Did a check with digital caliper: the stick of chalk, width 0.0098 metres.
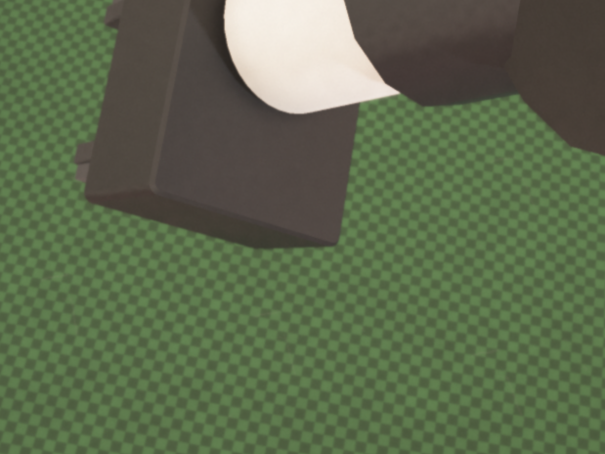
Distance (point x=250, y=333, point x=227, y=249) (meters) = 0.141
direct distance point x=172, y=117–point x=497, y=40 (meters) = 0.083
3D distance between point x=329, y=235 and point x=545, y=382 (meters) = 1.196
